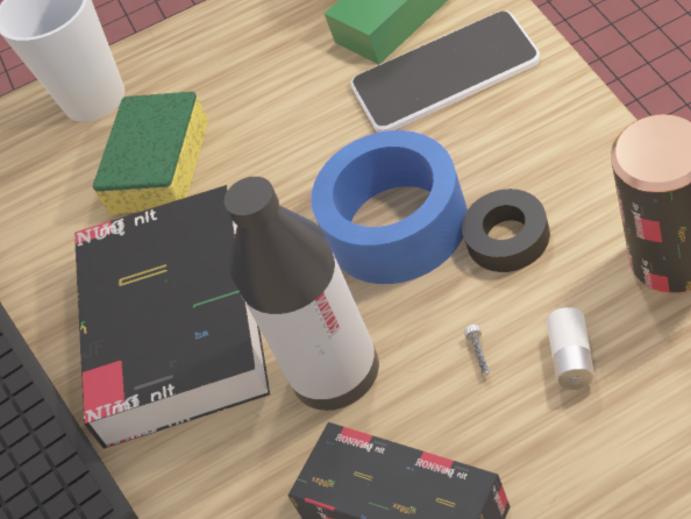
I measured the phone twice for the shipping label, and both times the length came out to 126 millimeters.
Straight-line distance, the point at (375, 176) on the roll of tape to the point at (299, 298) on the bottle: 184 millimeters.
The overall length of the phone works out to 126 millimeters.
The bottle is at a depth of 730 millimeters.
